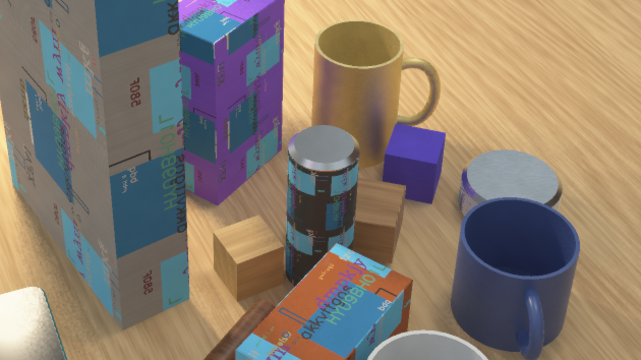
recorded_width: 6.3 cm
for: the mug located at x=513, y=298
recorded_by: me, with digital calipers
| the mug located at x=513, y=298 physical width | 6.3 cm |
